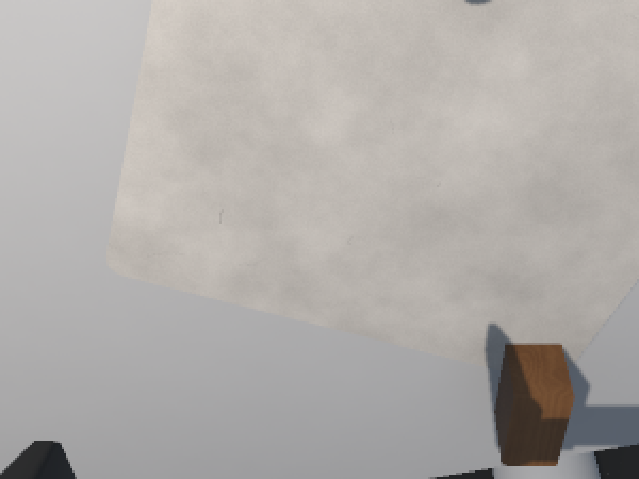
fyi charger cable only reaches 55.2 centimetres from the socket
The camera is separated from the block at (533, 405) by 37.7 centimetres.
